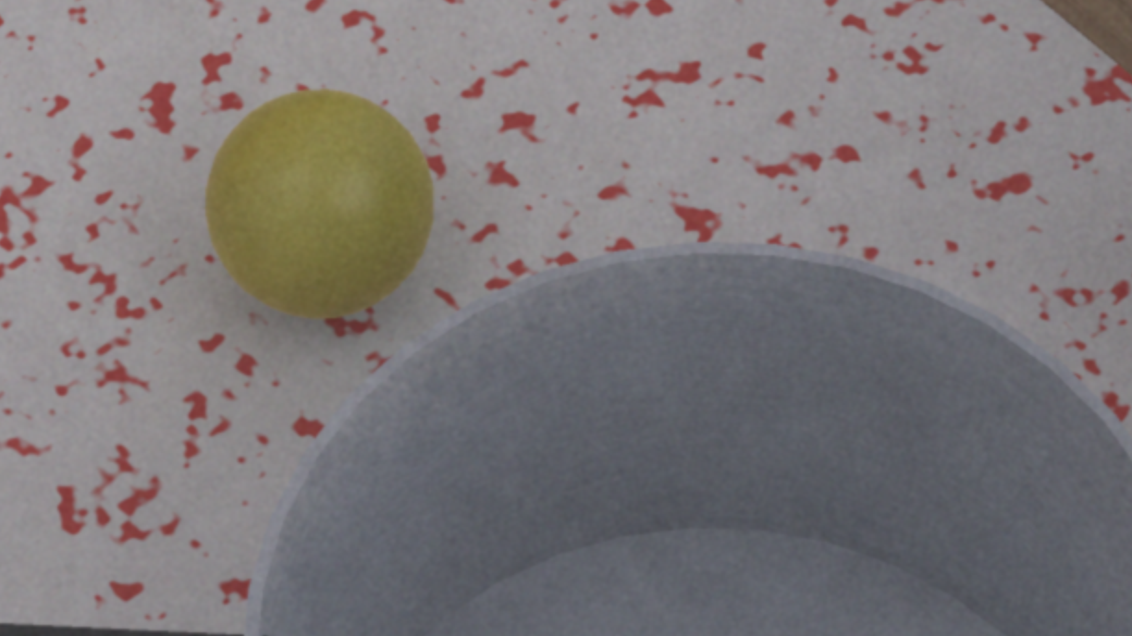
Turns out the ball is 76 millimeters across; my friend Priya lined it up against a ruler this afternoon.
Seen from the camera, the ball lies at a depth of 1404 millimeters.
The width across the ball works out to 76 millimeters.
